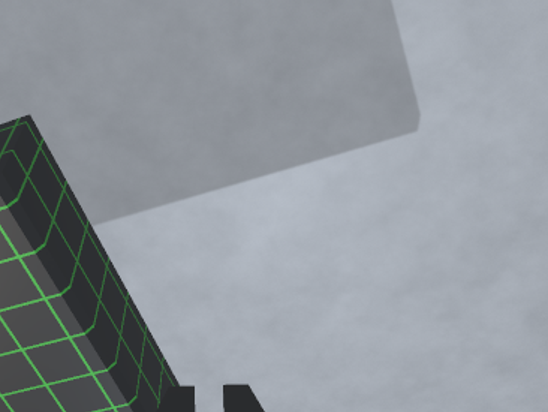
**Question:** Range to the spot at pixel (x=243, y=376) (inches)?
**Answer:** 42.6 inches

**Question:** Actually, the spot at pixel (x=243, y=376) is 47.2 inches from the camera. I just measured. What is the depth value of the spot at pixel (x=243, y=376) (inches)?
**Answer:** 47.2 inches

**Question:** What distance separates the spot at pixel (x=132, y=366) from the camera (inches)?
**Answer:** 8.6 inches

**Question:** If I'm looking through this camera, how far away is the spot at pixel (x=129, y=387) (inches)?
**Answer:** 8.4 inches

